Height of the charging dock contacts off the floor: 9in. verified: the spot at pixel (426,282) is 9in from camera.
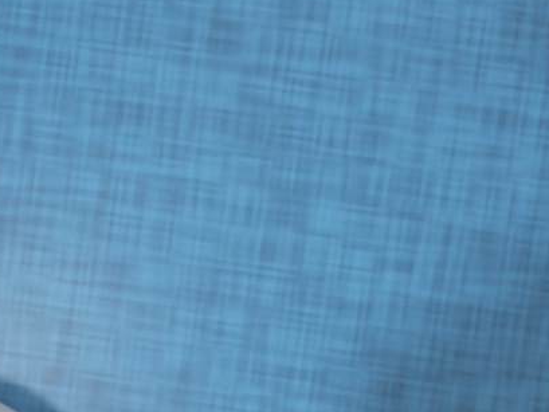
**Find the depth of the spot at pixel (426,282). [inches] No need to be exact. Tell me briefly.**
According to the information above, 9in.

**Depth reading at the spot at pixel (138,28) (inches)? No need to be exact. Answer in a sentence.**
The camera is 9in from the spot at pixel (138,28).

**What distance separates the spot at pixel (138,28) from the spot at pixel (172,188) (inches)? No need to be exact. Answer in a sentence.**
I get 2in.

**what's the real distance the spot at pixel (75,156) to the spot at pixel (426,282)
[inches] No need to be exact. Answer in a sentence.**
I get 5in.

